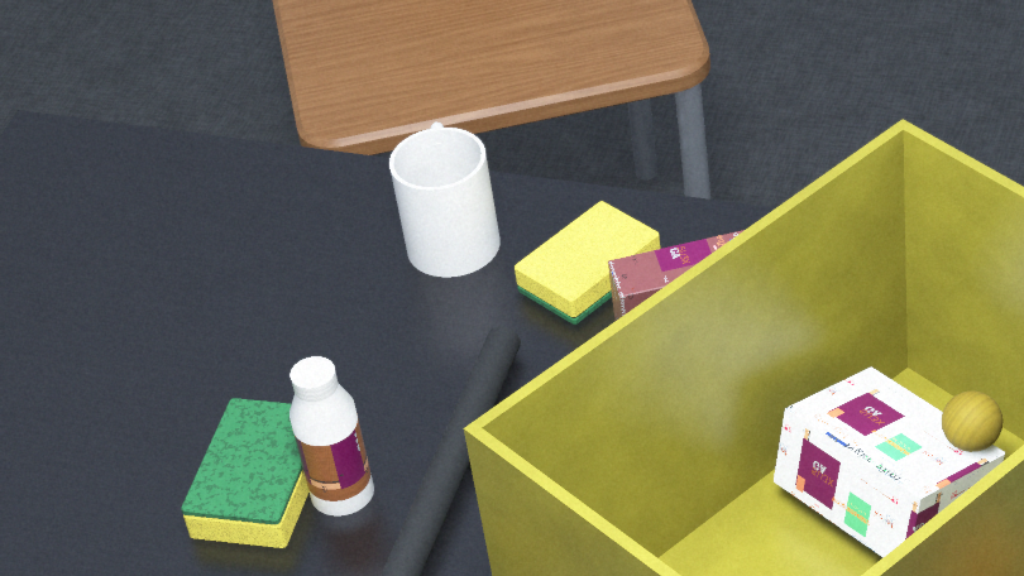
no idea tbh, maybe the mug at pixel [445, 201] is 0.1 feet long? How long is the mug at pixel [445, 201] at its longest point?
About 0.4 feet

